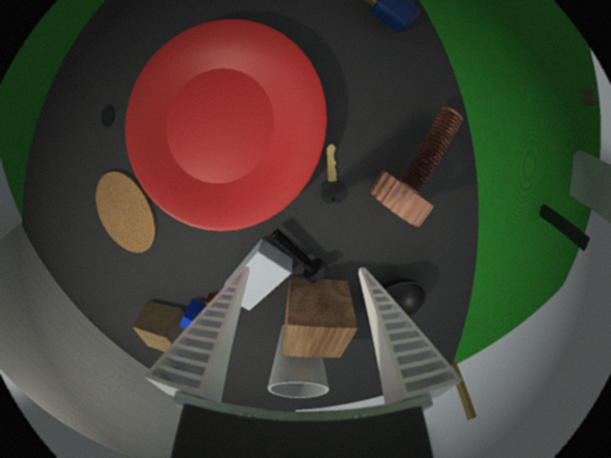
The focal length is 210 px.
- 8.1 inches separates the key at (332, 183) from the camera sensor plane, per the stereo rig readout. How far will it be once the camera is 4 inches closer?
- 4.1 inches
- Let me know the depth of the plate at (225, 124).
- Approximately 6.8 inches
